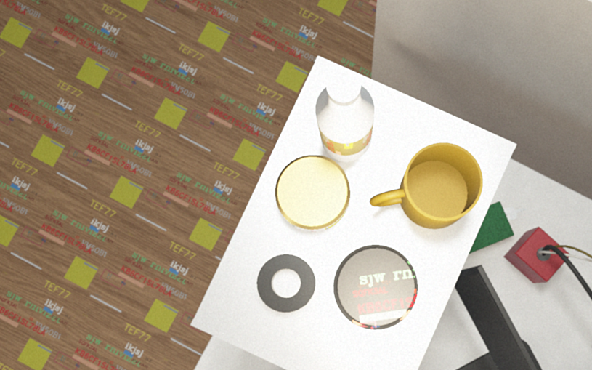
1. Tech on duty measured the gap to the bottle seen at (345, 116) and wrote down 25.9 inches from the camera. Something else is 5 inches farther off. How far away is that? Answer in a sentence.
That would be 30.9 inches.
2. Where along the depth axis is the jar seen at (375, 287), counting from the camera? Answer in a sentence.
The camera is 27.5 inches from the jar seen at (375, 287).
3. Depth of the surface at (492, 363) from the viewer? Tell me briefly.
50.8 inches from the camera.
